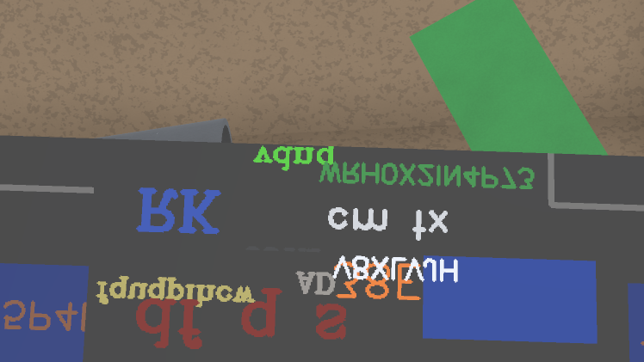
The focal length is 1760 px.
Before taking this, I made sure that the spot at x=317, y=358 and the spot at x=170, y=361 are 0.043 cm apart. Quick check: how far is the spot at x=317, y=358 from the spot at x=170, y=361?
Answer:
About 0.043 m, going by the photo. Is 0.043 cm a typo?
